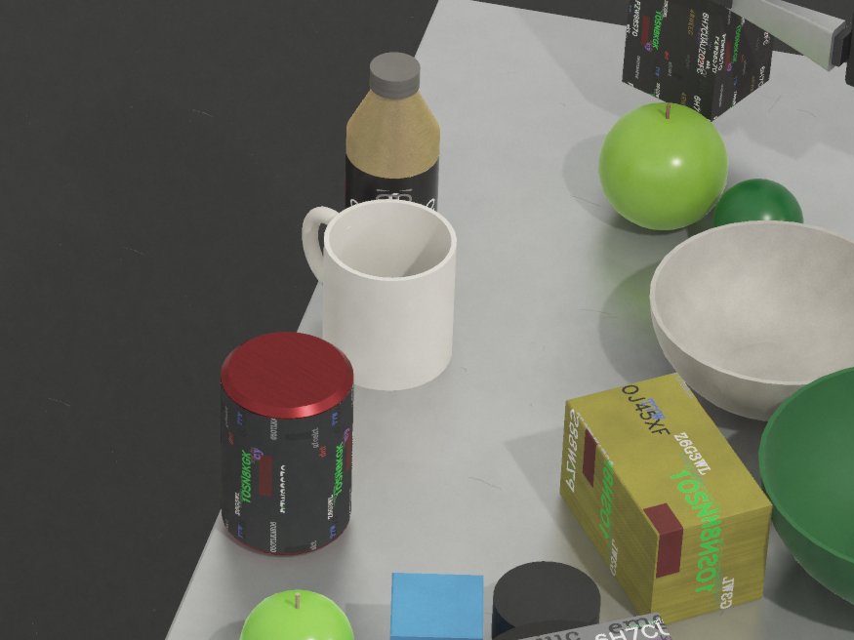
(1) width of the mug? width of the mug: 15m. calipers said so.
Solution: I think there's been a mix-up: it looks like 0.08m, not 15m.
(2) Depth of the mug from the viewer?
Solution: 2.35m or so.
